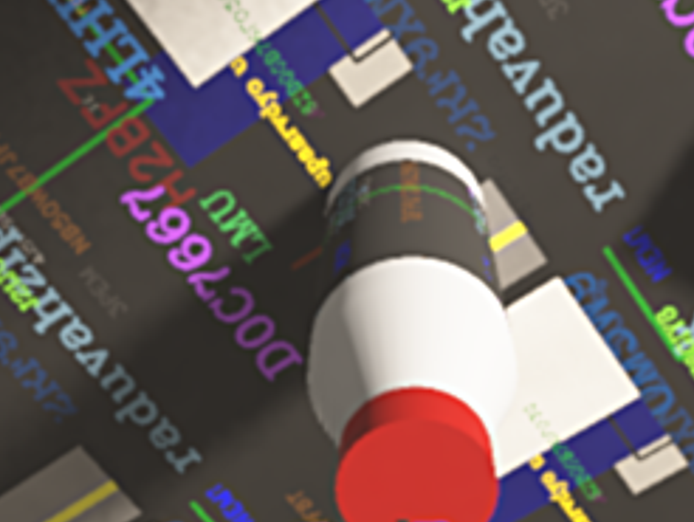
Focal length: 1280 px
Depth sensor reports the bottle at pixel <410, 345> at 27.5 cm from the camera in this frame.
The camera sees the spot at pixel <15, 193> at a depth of 39.9 cm.
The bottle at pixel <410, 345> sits 27.5 cm from the camera.
